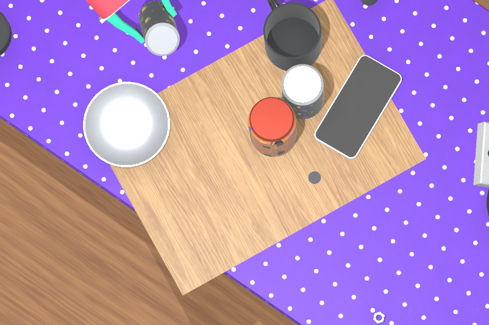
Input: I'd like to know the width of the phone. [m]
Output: 0.08 m.
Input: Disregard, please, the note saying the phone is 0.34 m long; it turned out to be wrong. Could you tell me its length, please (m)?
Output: 0.16 m.
